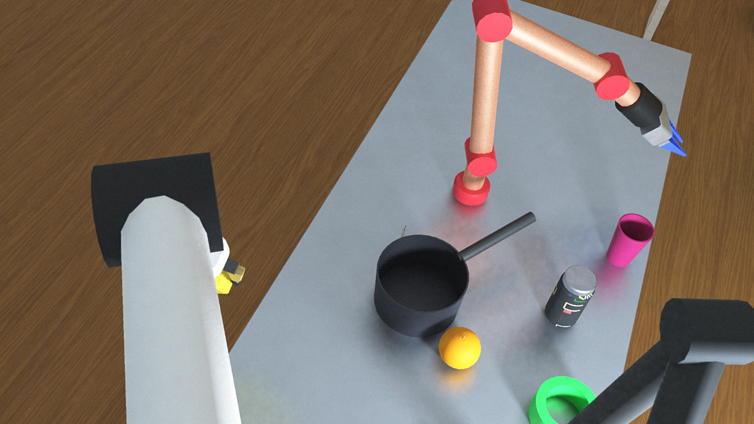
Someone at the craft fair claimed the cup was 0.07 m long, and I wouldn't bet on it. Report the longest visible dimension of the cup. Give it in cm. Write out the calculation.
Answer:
Distance: about 140.3 cm
Endpoints: (607, 259), (645, 217)
Size in the image = sqrt((645 - 607)^2 + (259 - 217)^2) = 57 px
Focal length: about 700 px
Physical size = distance * size in the image / focal length = 140.3 * 57 / 700 = 11.4 cm
